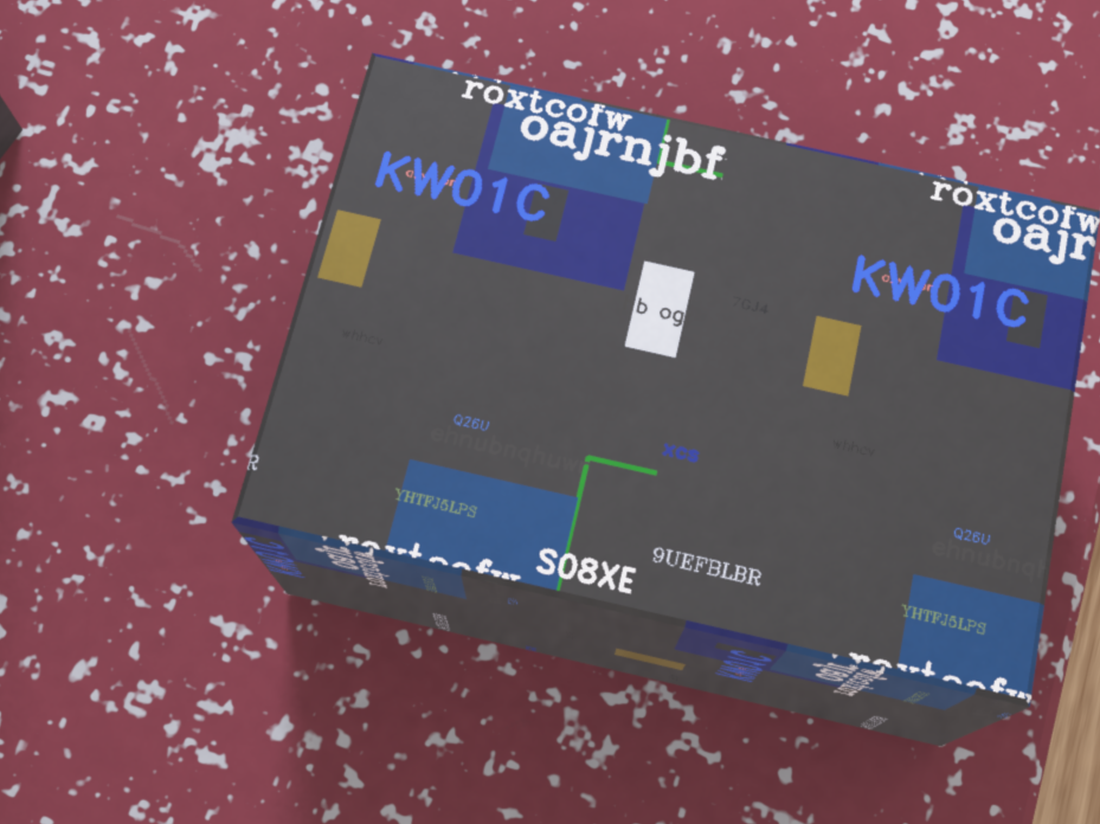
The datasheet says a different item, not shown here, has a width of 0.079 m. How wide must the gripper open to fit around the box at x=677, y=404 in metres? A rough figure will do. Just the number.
0.1
